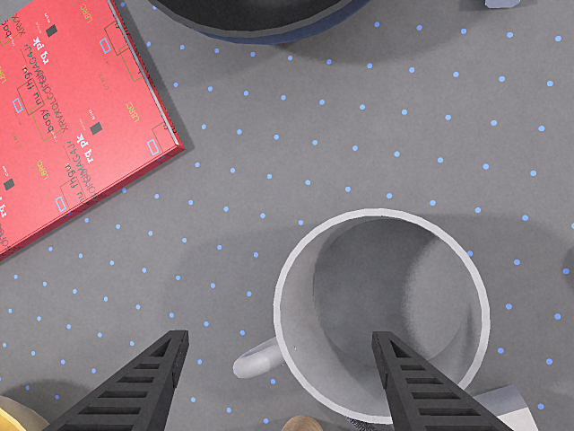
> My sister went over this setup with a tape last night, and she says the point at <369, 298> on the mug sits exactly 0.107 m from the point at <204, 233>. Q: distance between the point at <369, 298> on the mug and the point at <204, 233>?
0.107 m
